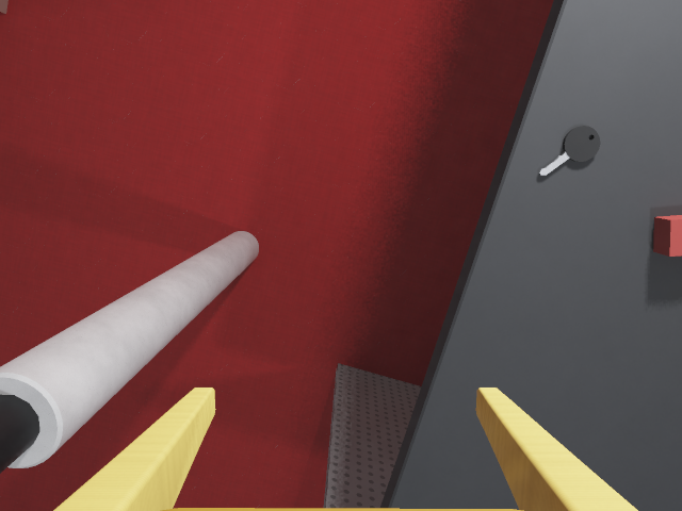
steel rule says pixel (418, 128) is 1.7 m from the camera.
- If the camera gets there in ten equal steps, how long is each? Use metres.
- 0.17 m
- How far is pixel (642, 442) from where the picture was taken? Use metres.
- about 0.598 m
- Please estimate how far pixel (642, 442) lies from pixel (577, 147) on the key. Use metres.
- about 0.368 m
